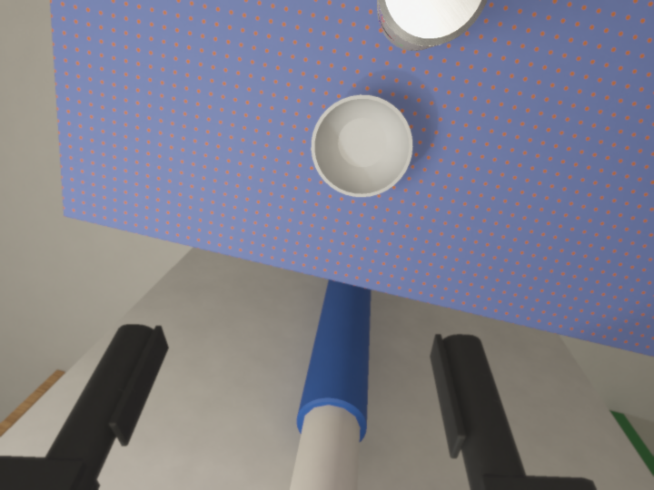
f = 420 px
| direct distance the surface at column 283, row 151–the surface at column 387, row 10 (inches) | 7.4 |
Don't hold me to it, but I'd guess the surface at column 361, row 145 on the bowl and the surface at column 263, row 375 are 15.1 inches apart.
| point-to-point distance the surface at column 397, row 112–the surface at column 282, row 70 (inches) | 4.5 |
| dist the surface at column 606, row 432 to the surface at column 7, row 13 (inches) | 62.7 |
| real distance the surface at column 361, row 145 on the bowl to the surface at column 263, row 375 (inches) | 15.9 |
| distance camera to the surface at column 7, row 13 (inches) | 41.4 |
